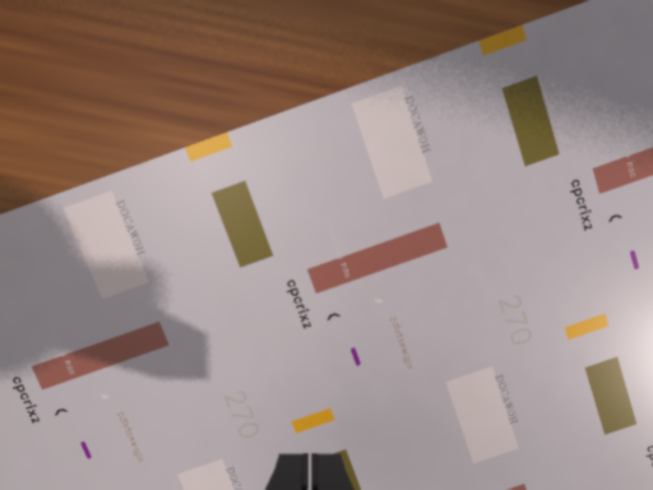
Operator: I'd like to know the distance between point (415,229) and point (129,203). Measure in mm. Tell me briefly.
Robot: The direct distance between point (415,229) and point (129,203) works out to 94 millimeters.
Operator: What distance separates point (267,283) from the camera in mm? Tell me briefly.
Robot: Along the camera's viewing axis, point (267,283) is 182 millimeters out.
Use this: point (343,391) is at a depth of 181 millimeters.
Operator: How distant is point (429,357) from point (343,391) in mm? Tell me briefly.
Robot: The distance from point (343,391) to point (429,357) is 30 millimeters.
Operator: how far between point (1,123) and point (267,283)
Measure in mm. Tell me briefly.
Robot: In the real scene, point (1,123) and point (267,283) are separated by 95 millimeters, point to point.
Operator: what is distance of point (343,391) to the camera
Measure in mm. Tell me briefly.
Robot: The range from the camera to point (343,391) is 181 millimeters.
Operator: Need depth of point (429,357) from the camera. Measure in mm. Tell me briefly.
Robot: In camera coordinates, point (429,357) has a depth of 180 millimeters.
